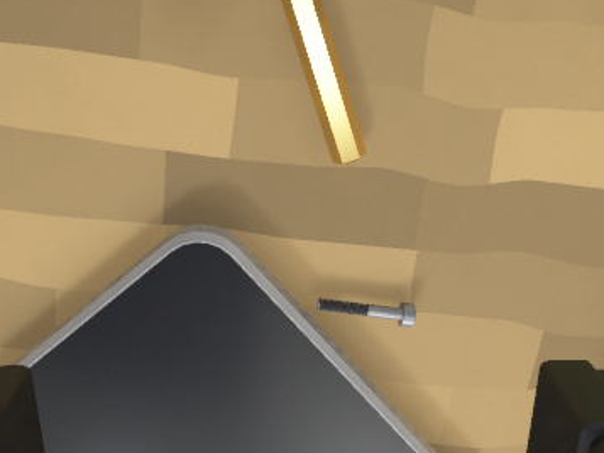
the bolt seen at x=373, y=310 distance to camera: 14.5cm.
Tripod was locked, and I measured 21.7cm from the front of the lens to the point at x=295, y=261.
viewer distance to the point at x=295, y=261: 21.7cm.
